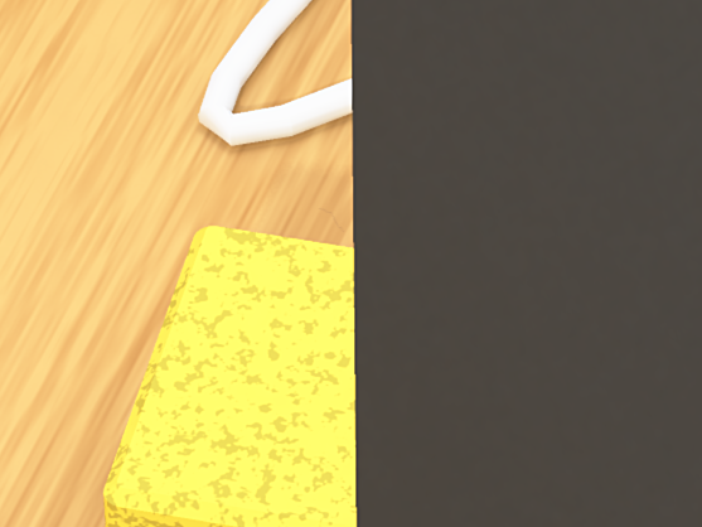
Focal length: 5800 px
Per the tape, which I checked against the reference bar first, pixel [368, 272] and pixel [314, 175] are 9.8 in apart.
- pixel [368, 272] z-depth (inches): 17.1
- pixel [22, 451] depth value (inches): 25.7
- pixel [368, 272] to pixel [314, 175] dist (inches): 9.8
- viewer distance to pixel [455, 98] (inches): 16.2
